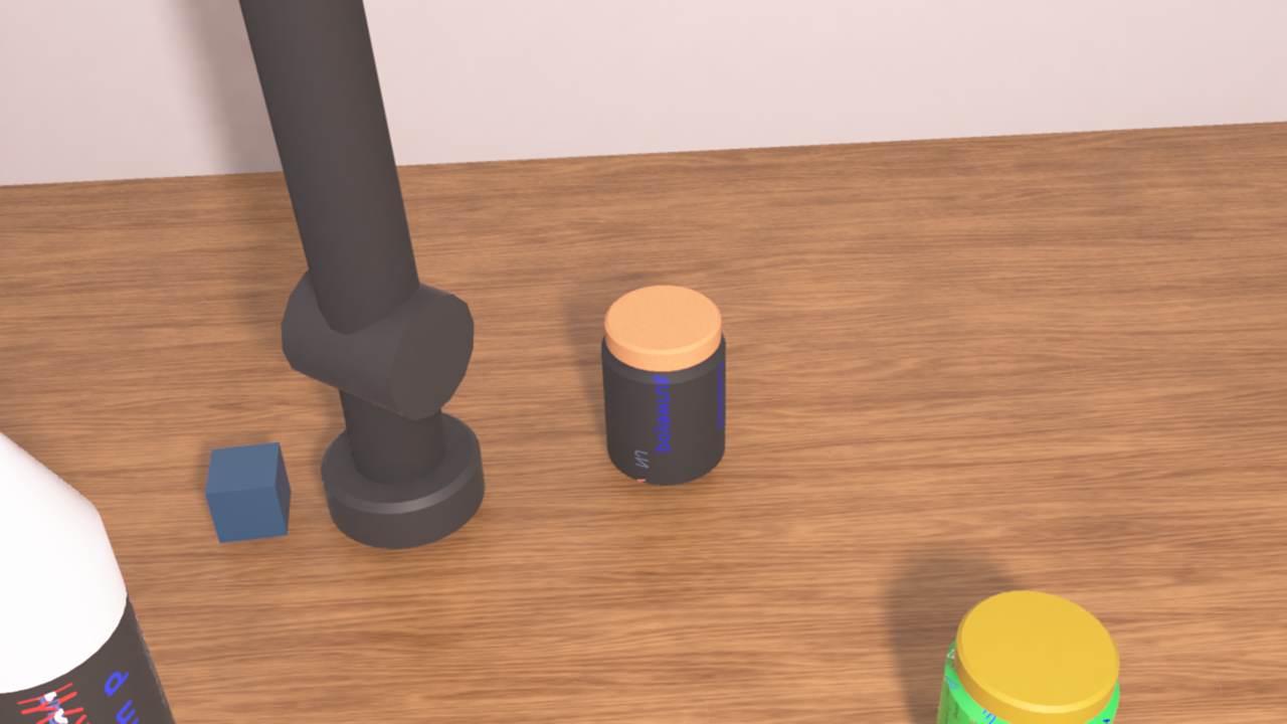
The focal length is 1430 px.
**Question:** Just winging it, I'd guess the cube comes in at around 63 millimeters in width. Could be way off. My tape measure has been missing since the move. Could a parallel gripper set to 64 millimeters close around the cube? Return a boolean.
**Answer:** True

